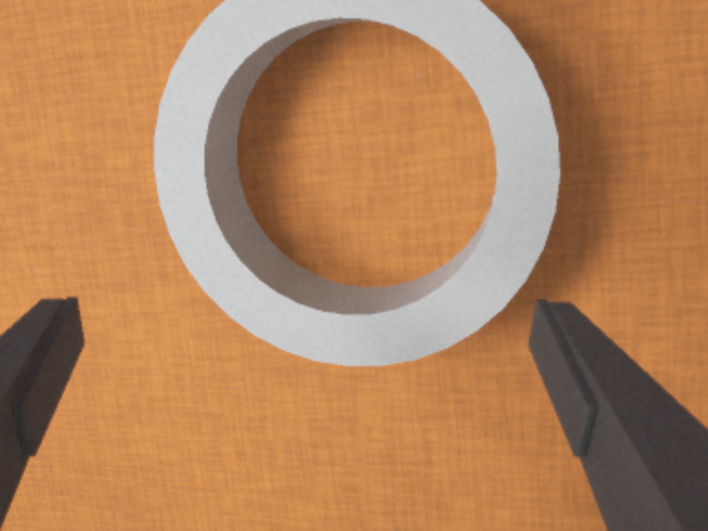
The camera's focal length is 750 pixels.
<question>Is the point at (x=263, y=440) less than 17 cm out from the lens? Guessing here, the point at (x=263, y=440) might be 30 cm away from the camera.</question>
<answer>No</answer>
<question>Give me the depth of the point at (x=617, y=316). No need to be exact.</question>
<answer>Around 21 cm</answer>
